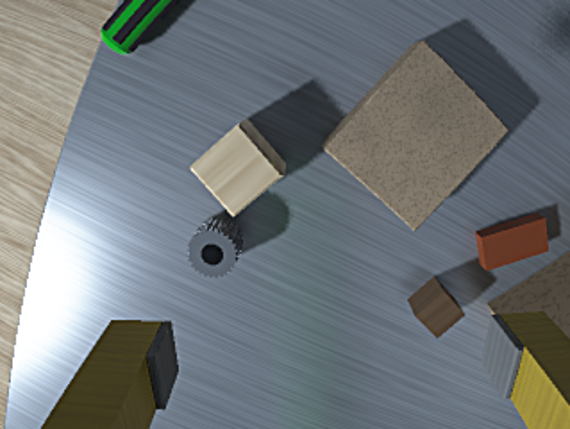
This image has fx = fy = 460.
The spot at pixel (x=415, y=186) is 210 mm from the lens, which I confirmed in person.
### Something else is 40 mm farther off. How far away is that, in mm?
That comes to 250 mm.

